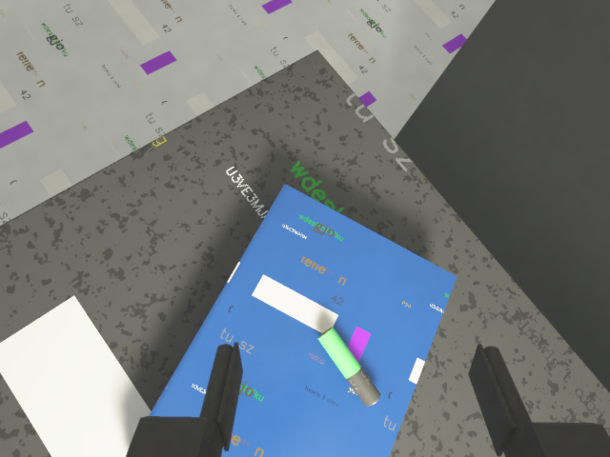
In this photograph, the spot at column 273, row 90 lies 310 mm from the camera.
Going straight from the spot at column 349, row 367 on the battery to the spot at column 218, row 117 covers 194 mm.
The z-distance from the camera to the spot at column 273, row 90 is 310 mm.
